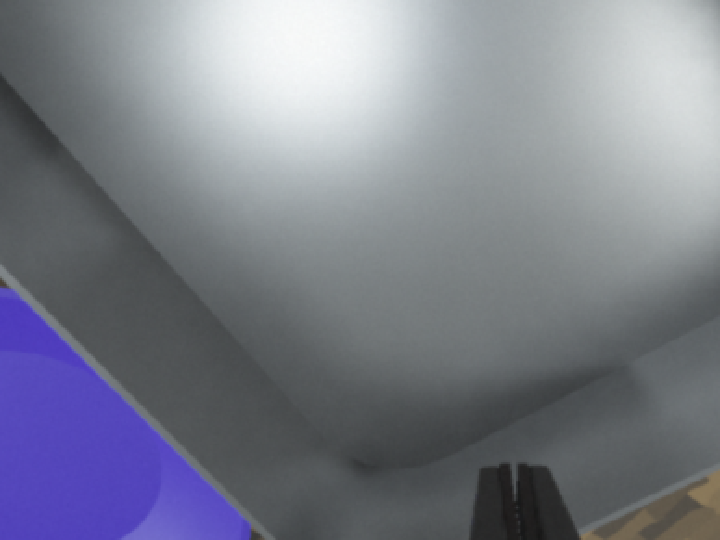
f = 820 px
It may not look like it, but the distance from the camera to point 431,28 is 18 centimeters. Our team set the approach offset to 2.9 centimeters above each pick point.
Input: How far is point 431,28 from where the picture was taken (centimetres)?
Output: 18cm
